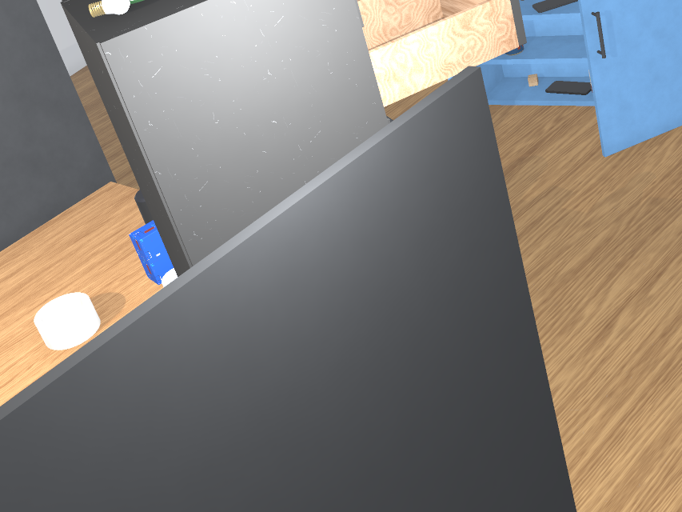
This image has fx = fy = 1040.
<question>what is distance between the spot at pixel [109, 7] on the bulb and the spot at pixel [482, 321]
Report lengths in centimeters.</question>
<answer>Just about 66 cm.</answer>
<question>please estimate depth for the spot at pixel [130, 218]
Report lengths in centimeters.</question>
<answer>Looks like 215.1 cm.</answer>
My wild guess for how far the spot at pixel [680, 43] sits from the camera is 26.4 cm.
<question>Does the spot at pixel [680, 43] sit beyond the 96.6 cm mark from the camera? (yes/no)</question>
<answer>yes</answer>
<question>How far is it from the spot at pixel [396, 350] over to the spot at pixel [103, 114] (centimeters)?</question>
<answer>Just about 347.8 cm.</answer>
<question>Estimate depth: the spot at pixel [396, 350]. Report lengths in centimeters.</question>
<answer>That's 135.9 cm.</answer>
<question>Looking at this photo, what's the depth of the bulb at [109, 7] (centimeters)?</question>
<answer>About 125 cm.</answer>
